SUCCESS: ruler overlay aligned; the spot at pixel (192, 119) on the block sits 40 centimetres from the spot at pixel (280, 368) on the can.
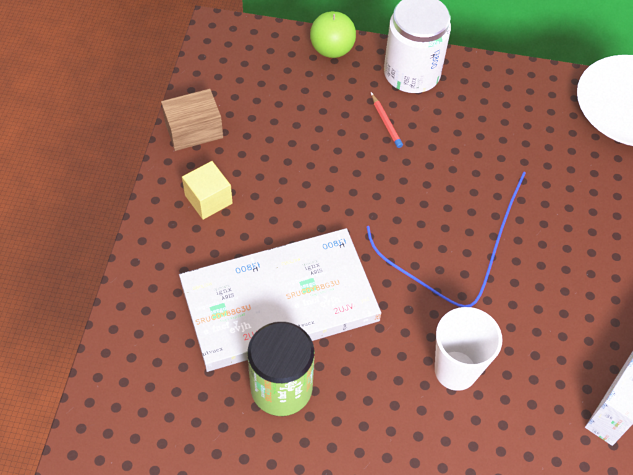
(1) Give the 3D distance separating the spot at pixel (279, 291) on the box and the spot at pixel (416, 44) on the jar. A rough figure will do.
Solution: 38 centimetres.
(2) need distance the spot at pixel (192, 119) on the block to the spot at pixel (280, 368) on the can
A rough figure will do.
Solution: 40 centimetres.
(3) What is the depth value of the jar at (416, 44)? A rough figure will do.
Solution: 123 centimetres.
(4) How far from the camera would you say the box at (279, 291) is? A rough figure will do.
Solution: 112 centimetres.
